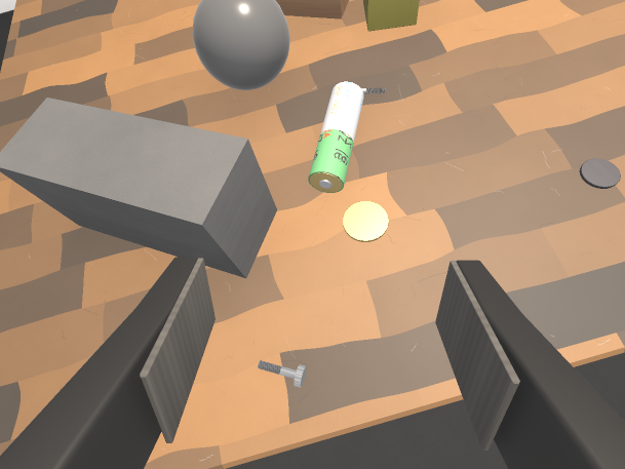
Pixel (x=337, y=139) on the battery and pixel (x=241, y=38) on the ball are 83 millimeters apart.
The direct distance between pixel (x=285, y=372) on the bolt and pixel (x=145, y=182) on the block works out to 106 millimeters.
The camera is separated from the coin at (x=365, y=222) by 204 millimeters.
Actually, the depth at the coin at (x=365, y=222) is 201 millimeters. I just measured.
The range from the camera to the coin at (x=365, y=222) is 201 millimeters.
